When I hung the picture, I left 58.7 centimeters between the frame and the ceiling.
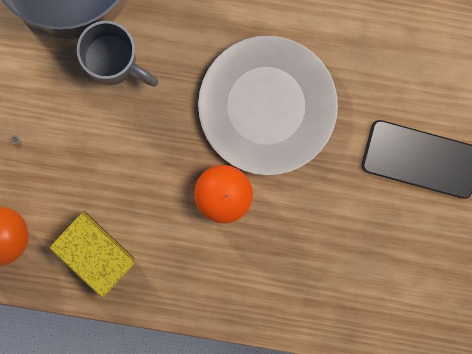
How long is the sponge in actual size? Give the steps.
Depth ≈ 88.4 cm
Opposite edges: (66, 229), (119, 279)
Span in pixels = √((119 − 66)² + (279 − 229)²) = 73 px
Focal length ≈ 740 px
Actual span = depth × span in pixels / focal length = 88.4 × 73 / 740 = 8.7 cm
